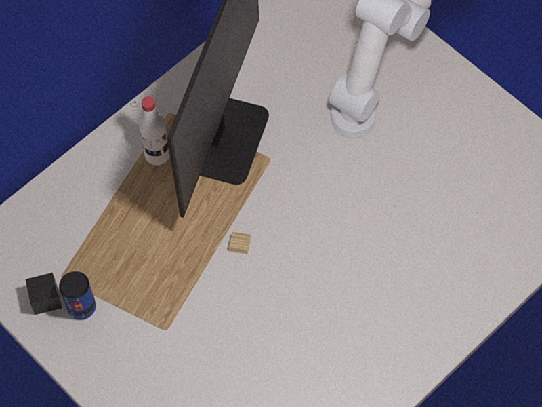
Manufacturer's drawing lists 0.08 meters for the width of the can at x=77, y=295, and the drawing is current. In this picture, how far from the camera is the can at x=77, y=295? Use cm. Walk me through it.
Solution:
True size ~ 8.0 cm (as stated)
Endpoints: (63, 300), (92, 290)
Size in the image = sqrt((92 - 63)**2 + (300 - 290)**2) = 31 px
Focal length ~ 1420 px
Distance from the camera = focal length * true size / size in the image = 1420 * 8.0 / 31 = 366.5 cm
